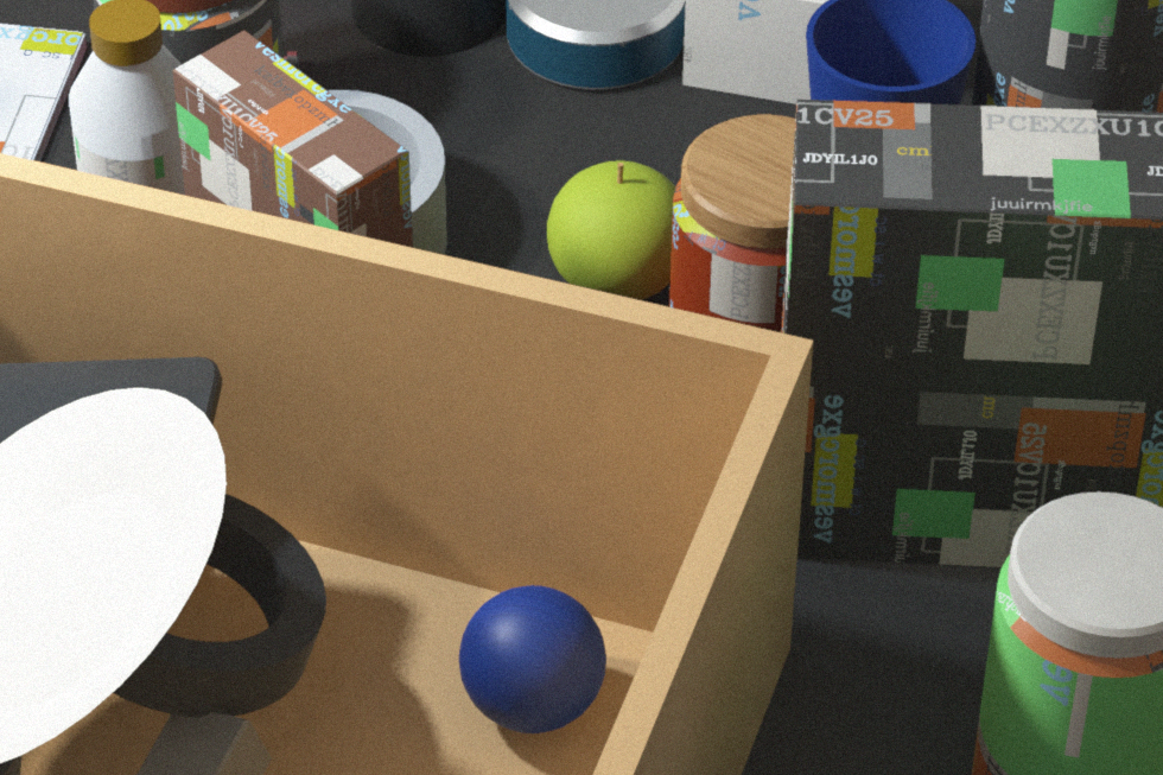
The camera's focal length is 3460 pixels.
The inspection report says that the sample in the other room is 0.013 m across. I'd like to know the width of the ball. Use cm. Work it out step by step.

Distance from the camera ≈ 131.8 cm
Opposite edges: (480, 607), (584, 711)
Size in the image = √((584 - 480)² + (711 - 607)²) = 147 px
Actual size = distance from the camera × size in the image / focal length = 131.8 × 147 / 3460 = 5.6 cm
